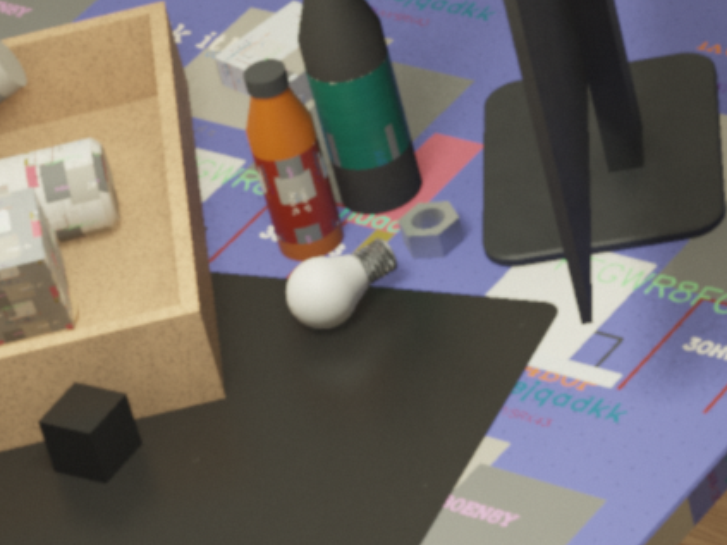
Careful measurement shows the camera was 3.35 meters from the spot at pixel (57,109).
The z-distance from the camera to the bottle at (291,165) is 3.1 meters.
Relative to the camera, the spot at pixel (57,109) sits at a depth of 3.35 meters.
